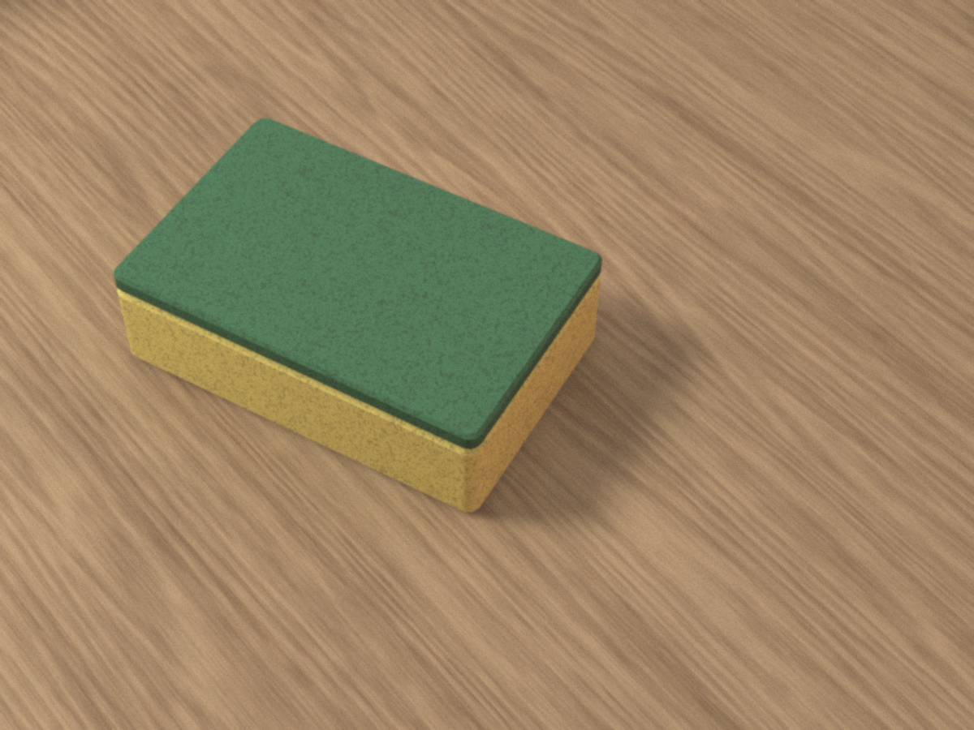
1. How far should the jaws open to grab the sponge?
3.2 in
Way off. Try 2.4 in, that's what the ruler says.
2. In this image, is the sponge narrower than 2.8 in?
yes
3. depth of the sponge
13.4 in
